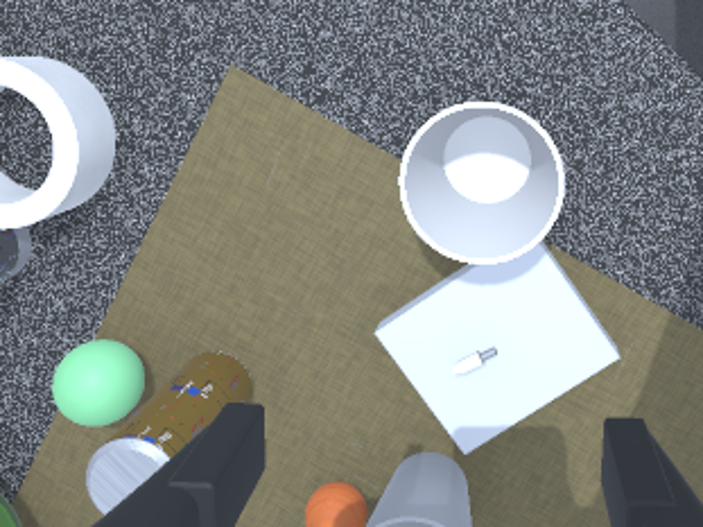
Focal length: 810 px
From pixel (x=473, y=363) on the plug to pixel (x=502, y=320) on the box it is 3.4 cm.
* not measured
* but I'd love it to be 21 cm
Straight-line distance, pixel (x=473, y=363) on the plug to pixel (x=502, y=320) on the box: 3.4 cm.
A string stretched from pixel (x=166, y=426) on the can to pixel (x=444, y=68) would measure 27.2 cm.
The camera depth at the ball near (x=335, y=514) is 57 cm.
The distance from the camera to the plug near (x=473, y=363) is 53 cm.
